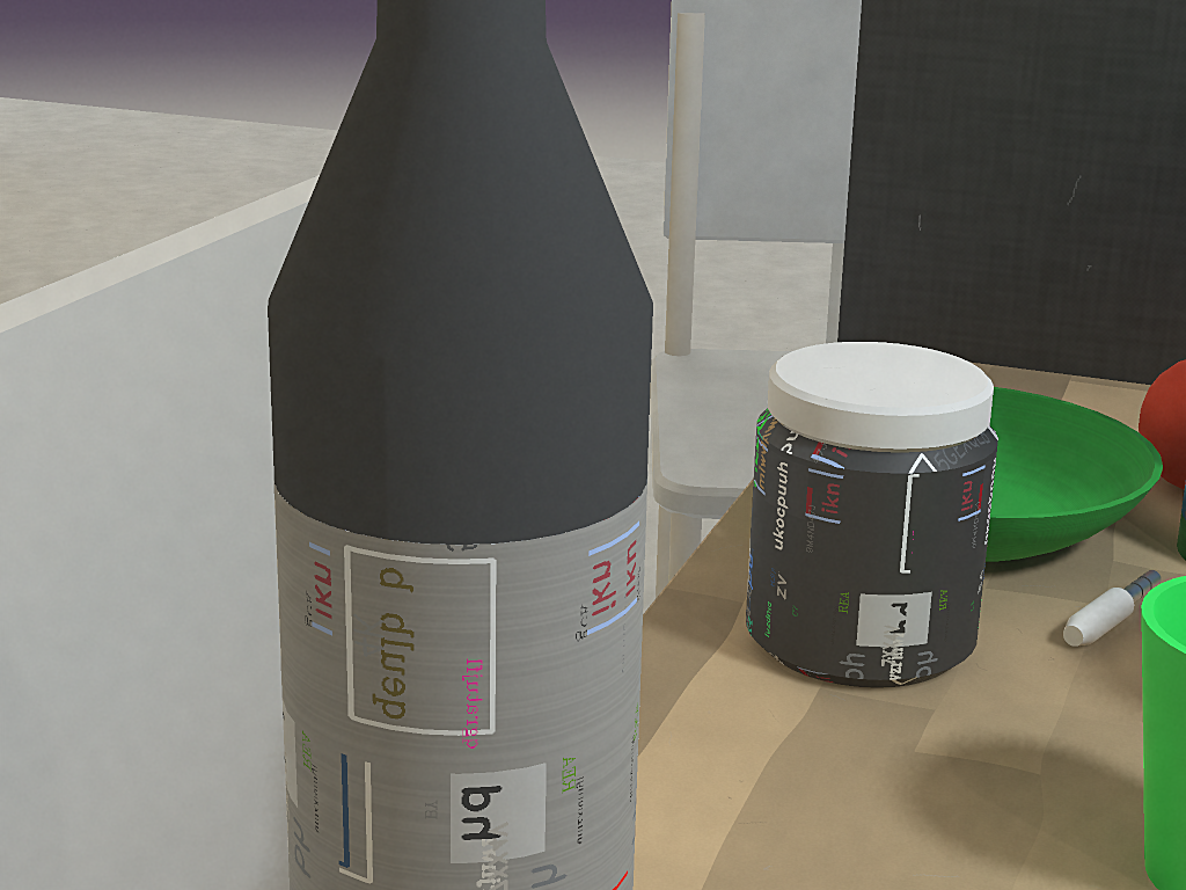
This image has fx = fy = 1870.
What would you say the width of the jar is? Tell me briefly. Around 7.7 centimetres across.
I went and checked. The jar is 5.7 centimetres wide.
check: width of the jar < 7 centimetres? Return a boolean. True
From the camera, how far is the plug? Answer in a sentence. It's 48.3 centimetres away.
